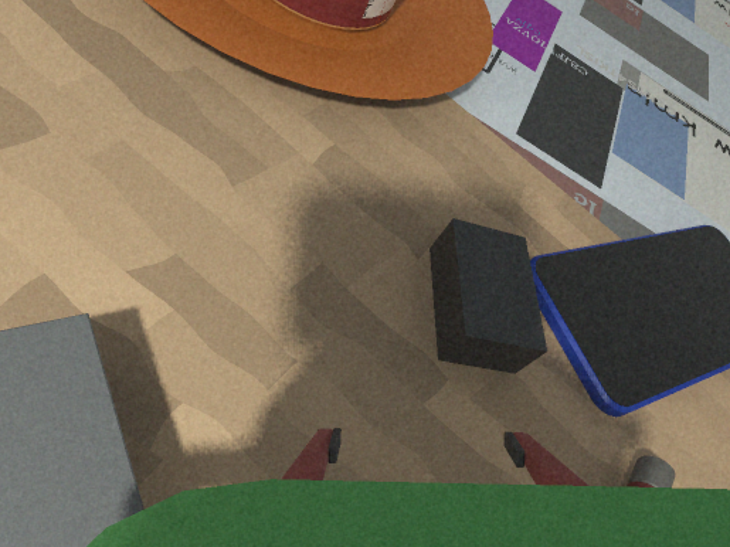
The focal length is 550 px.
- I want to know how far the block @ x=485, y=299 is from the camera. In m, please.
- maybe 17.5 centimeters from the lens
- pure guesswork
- approx. 0.199 m
